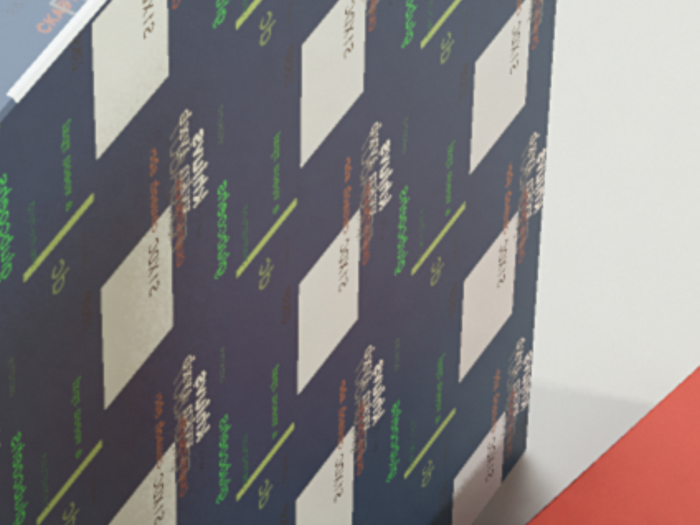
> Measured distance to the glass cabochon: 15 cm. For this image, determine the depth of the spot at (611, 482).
100.5 cm
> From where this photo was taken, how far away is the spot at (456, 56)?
92.1 cm
